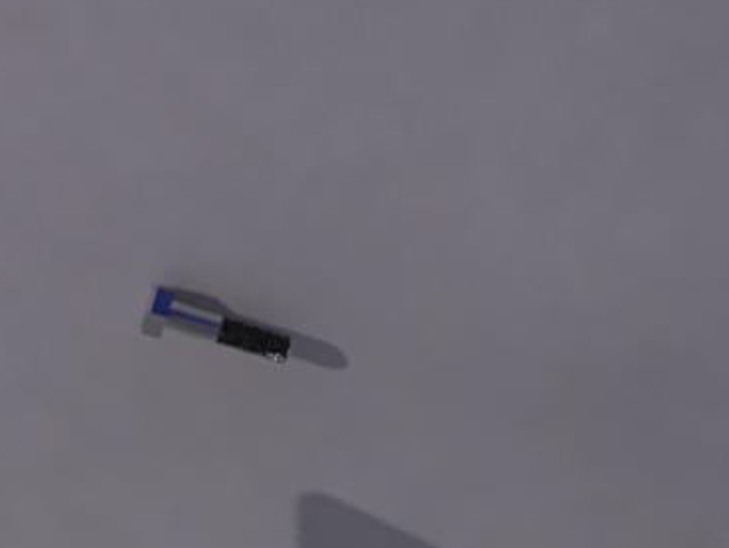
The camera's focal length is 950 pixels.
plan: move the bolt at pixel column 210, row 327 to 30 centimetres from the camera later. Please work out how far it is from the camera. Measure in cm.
Around 12.2 centimetres
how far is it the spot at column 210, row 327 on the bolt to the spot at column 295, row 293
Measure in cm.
Around 1.2 centimetres
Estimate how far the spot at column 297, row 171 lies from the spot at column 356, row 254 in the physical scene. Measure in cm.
Around 1.4 centimetres
